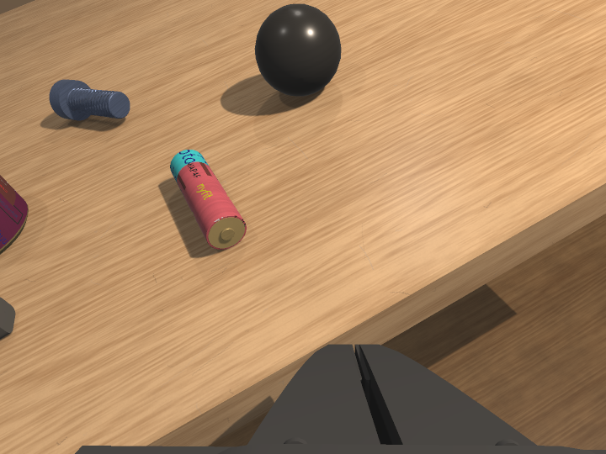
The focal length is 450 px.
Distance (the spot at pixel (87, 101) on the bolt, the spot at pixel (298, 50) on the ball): 173 millimetres
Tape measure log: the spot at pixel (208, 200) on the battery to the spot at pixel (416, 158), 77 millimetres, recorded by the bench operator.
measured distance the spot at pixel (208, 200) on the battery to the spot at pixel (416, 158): 77 millimetres
